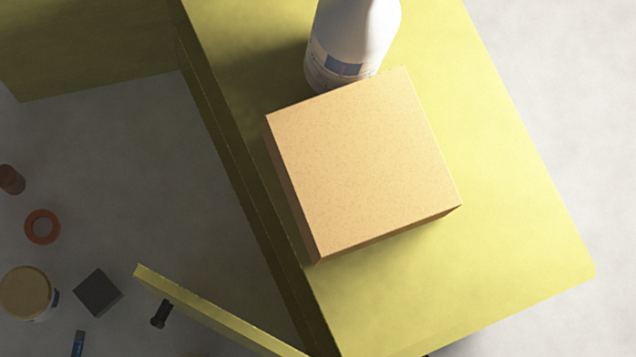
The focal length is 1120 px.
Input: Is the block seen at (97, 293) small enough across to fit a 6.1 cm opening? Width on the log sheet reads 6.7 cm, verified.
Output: No
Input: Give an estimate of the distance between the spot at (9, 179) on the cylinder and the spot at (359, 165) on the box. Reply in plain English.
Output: Straight line: 91.8 cm.
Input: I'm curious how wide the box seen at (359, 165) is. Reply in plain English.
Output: 20.6 cm wide.
